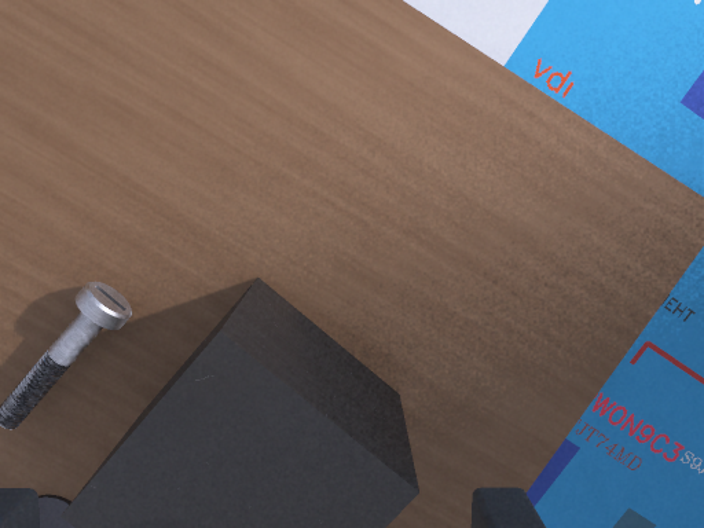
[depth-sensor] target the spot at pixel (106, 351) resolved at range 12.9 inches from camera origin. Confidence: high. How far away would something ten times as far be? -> 129 inches
